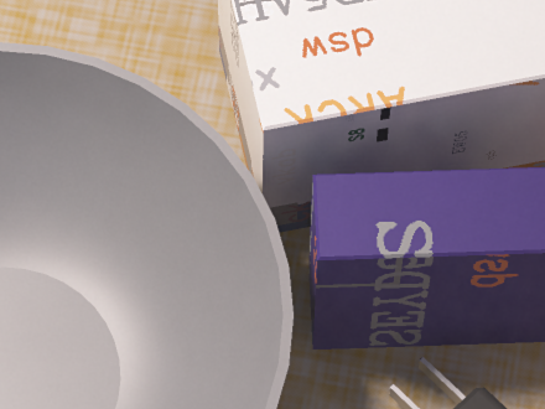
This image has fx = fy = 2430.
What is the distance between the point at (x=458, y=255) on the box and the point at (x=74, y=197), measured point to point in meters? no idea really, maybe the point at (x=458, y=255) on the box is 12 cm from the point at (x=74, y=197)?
~0.132 meters
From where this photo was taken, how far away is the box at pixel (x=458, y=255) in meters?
~0.688 meters
